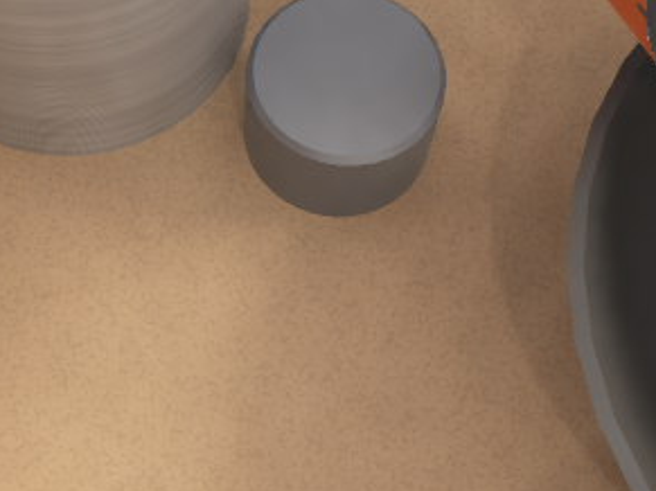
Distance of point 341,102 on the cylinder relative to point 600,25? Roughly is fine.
3 in

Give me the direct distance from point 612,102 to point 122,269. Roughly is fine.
4 in

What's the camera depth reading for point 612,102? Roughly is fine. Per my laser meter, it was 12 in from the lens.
12 in

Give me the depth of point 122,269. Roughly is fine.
13 in

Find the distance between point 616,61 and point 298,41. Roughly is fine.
3 in

